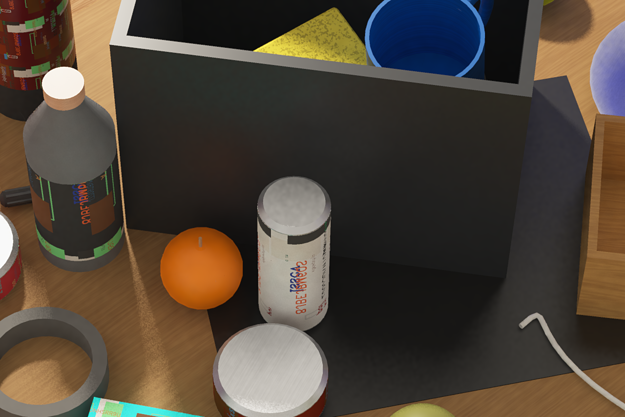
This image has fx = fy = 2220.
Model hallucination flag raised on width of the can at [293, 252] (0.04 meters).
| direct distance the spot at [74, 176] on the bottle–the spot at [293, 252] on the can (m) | 0.17 |
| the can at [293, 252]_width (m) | 0.05 |
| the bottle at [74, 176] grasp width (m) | 0.07 |
